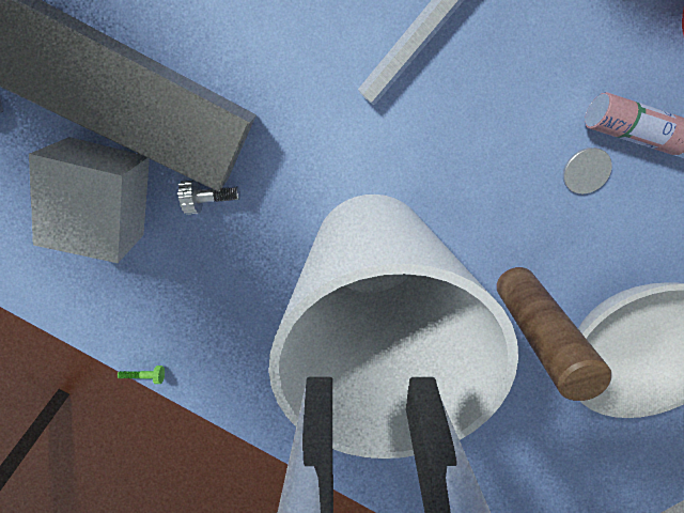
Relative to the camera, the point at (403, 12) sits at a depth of 168 mm.
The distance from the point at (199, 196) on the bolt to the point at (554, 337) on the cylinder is 152 mm.
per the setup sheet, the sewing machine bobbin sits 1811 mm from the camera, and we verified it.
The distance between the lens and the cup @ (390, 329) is 196 mm.
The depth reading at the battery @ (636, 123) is 174 mm.
